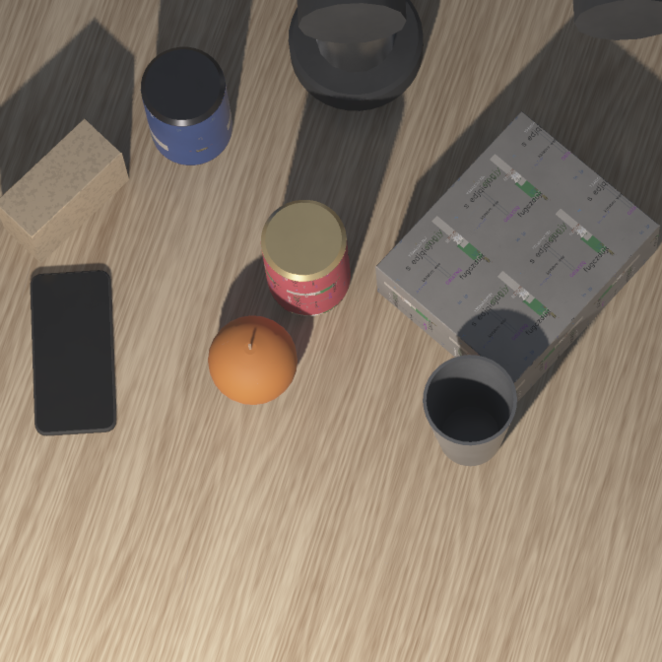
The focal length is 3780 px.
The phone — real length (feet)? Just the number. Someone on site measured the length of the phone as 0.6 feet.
0.6
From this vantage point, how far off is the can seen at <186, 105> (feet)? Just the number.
13.3
